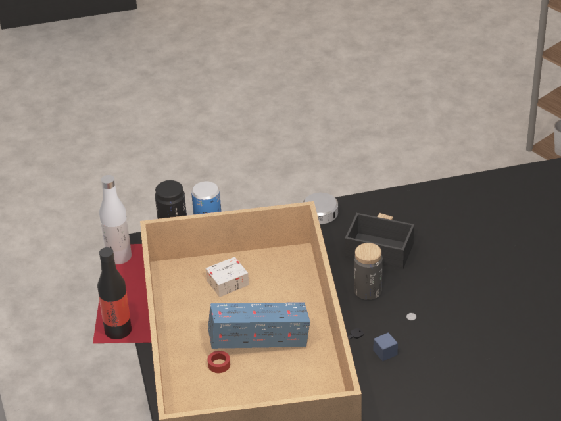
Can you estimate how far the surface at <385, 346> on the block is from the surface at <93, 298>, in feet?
4.4 ft
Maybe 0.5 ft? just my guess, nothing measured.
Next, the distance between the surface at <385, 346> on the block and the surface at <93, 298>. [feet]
4.4 ft
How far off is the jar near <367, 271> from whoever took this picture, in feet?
10 ft
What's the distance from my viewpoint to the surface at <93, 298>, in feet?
13.3 ft
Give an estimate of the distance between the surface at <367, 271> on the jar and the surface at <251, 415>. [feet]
1.6 ft
